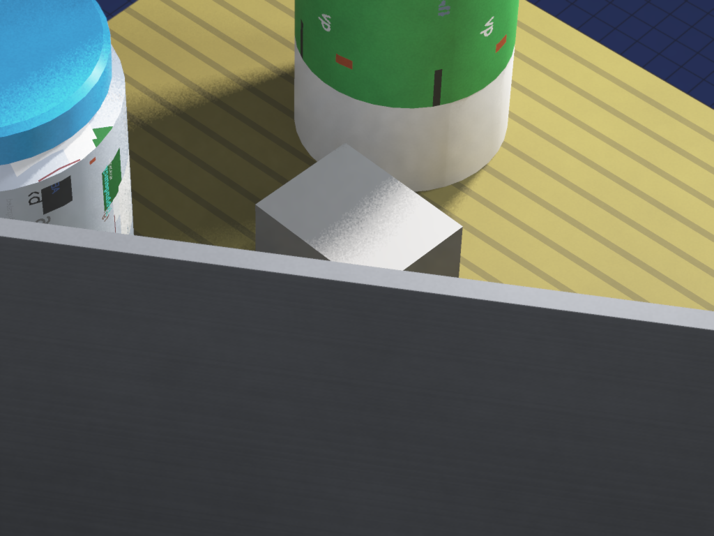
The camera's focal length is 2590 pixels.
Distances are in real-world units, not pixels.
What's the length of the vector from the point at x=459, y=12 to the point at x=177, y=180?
The distance is about 12.3 cm.
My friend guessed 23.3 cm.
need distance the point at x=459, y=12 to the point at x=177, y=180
They're about 12.3 cm apart.
